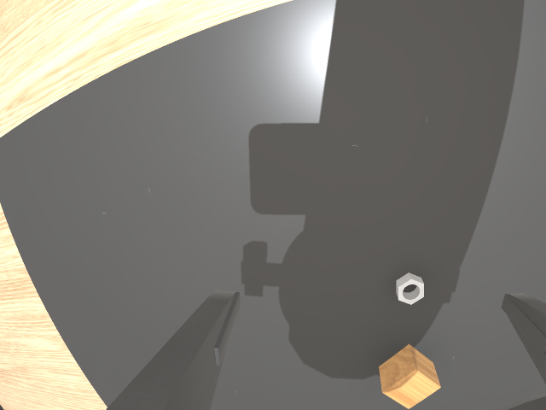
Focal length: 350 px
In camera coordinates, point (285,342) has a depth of 227 mm.
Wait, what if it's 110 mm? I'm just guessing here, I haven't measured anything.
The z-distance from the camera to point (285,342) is 227 mm.
